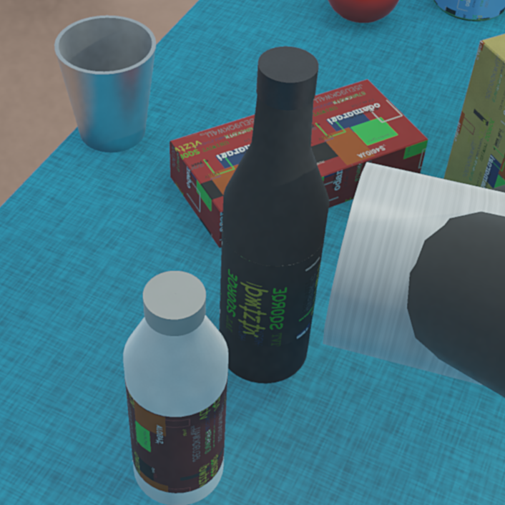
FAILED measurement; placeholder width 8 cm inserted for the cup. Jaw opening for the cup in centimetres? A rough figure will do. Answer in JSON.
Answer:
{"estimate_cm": 7}
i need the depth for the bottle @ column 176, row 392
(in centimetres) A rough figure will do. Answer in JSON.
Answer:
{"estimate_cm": 45}
